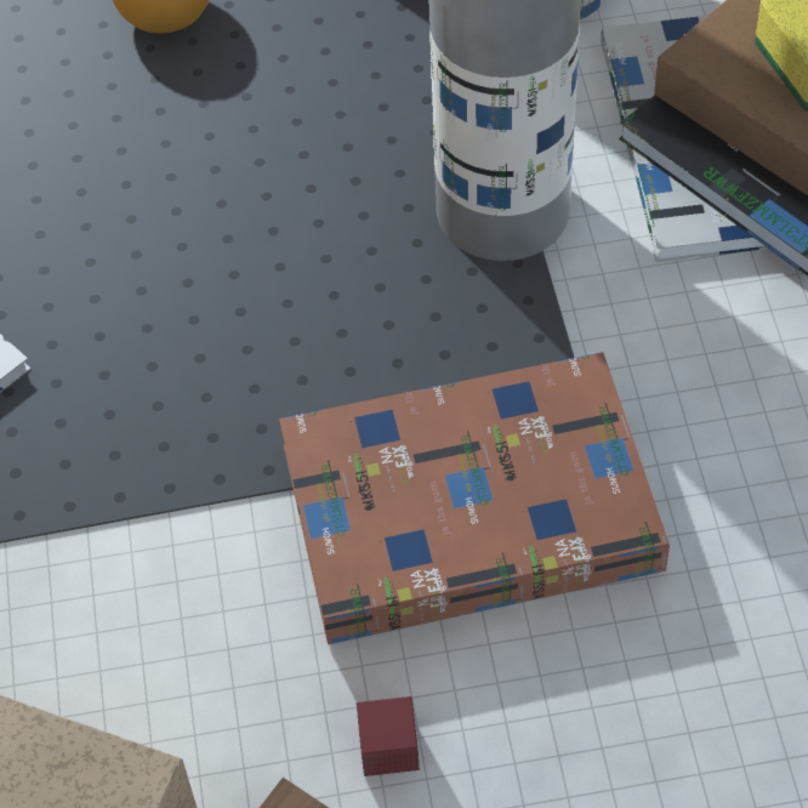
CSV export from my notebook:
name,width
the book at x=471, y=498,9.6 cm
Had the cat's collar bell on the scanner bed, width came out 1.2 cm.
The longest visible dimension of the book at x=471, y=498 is 13.6 cm.
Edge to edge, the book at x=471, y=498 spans 9.6 cm.
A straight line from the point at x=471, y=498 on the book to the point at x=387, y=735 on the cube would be 10.4 cm long.
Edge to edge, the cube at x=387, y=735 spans 2 cm.
